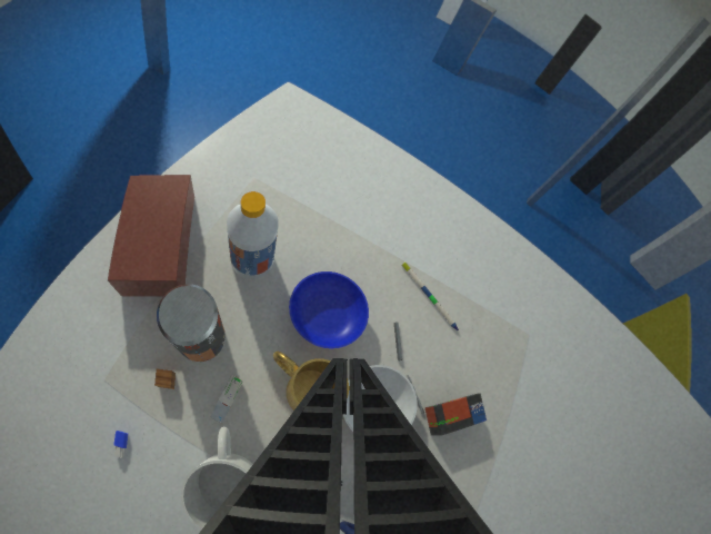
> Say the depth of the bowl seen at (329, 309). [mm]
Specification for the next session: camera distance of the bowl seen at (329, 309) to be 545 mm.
Approximately 528 mm.
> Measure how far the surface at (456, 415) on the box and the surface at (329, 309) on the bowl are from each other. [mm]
I'd say 247 mm.
